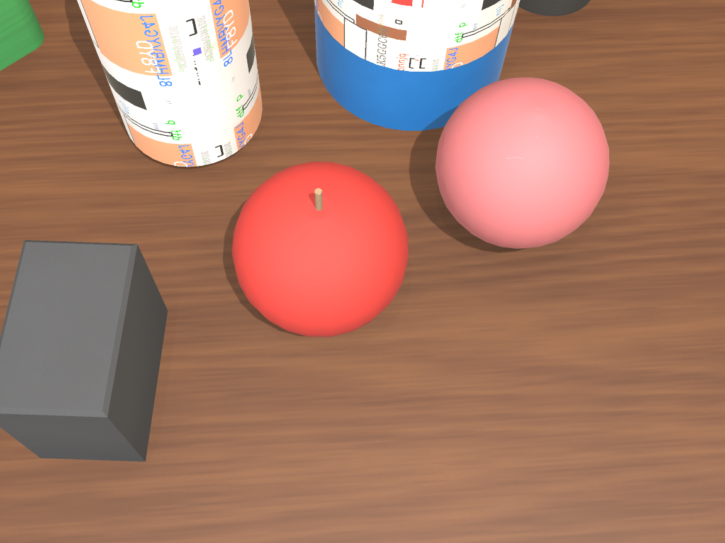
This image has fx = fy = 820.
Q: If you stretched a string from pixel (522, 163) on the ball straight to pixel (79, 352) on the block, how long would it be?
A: Somewhere around 16.2 cm.
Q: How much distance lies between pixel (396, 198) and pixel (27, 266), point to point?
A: Estimated: 15.3 cm.
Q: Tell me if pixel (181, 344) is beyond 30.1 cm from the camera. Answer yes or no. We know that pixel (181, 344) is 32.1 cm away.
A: yes
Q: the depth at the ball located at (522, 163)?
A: 29 cm.
